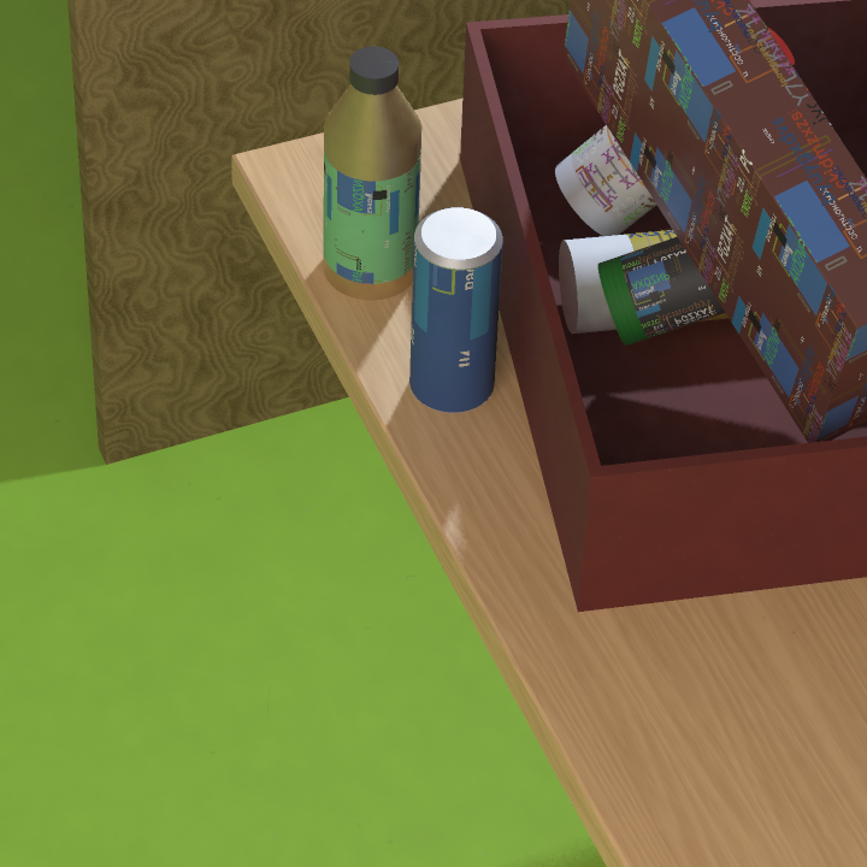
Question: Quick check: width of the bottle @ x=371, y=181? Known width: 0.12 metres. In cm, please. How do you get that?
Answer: True size = 12.0 cm (given)
No estimate is needed, so the answer is 12.0 cm.
